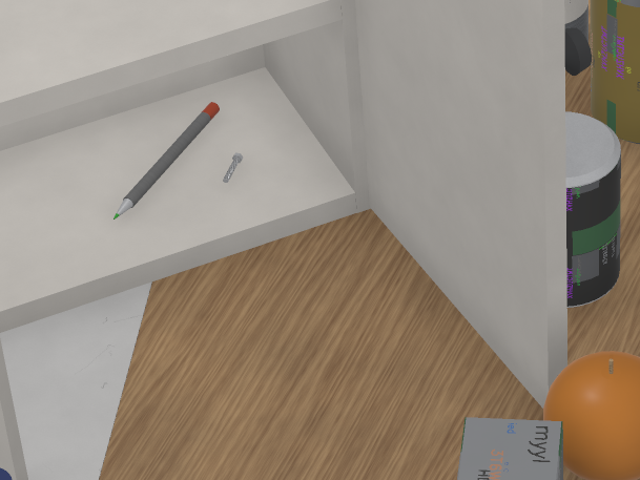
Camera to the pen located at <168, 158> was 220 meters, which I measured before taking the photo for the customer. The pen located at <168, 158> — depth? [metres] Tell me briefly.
I think there's been a mix-up: it looks like 1.87 meters, not 220 meters.

